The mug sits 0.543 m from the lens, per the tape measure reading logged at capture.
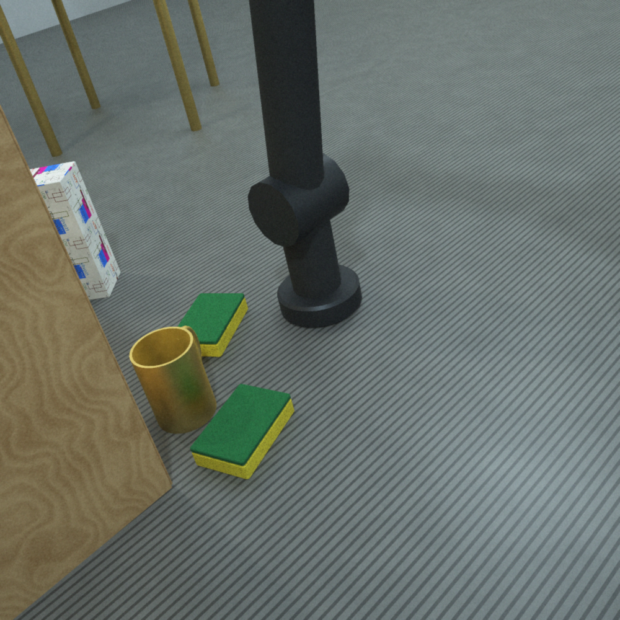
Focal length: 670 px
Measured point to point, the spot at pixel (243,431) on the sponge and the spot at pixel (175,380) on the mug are 0.07 m apart.
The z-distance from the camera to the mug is 0.543 m.
